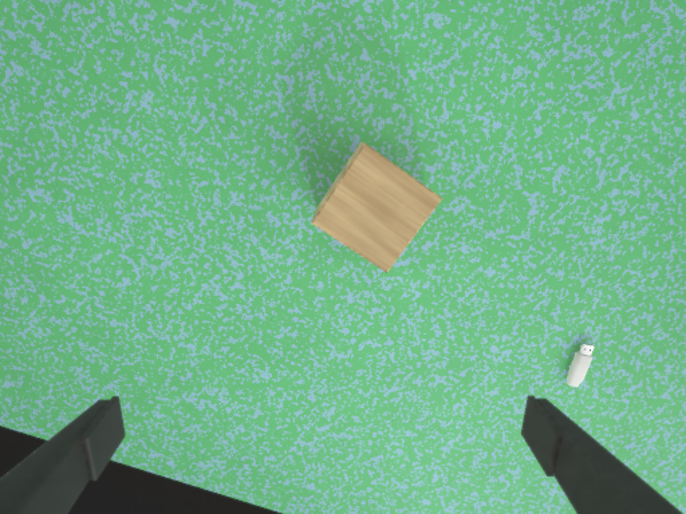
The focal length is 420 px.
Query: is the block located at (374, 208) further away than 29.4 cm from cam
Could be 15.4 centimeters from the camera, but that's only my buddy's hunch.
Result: No.
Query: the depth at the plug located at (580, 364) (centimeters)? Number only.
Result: 26.5
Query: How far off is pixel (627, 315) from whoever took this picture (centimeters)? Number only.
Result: 26.2
